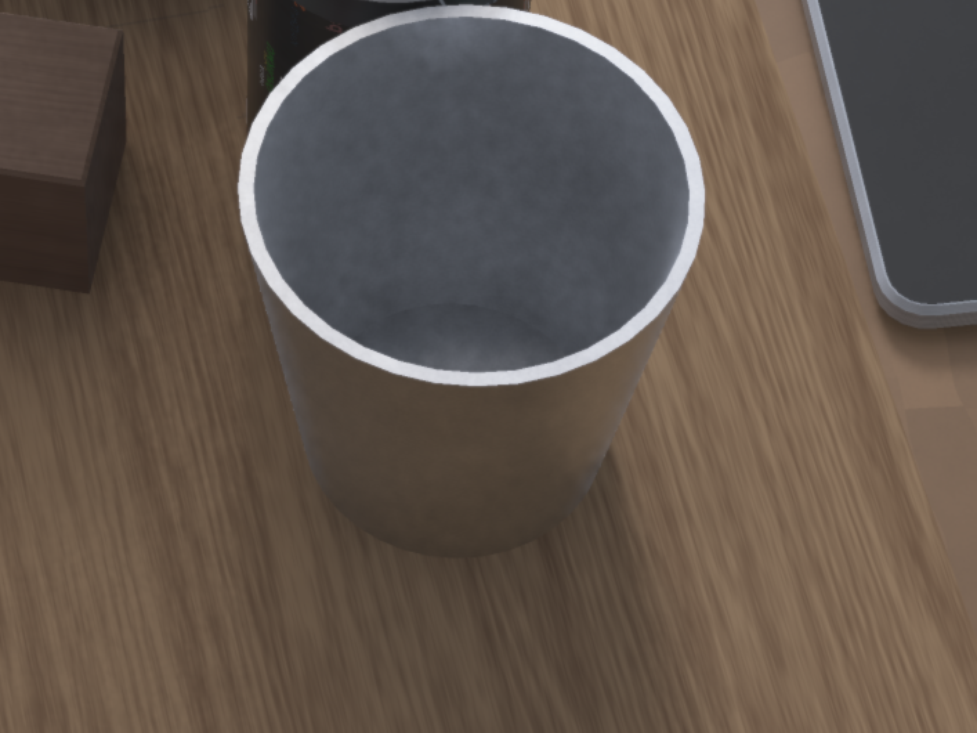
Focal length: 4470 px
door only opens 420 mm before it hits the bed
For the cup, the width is 88 mm.
